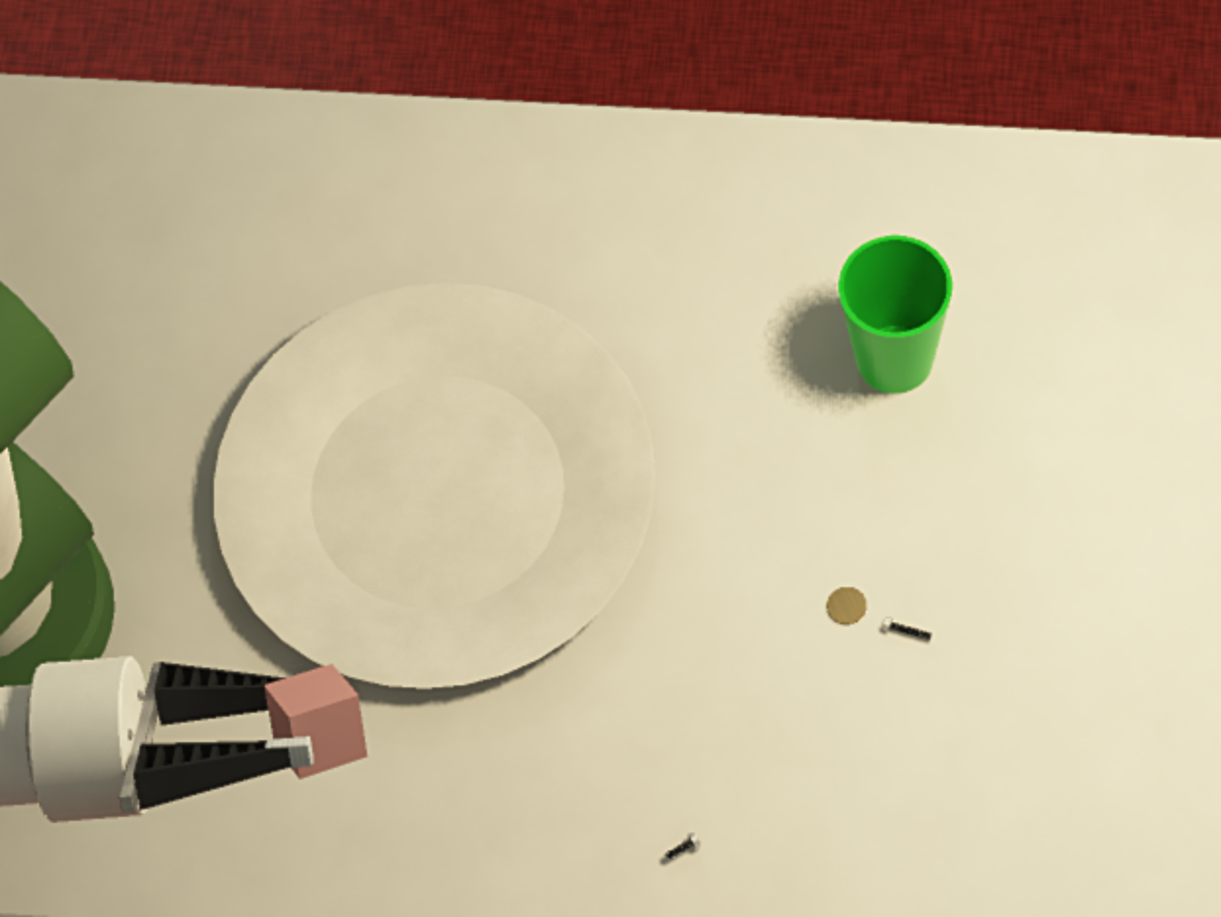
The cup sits 2.05 m from the camera.
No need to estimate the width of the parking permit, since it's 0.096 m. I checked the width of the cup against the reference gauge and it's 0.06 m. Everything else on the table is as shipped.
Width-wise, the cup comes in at 0.06 m.
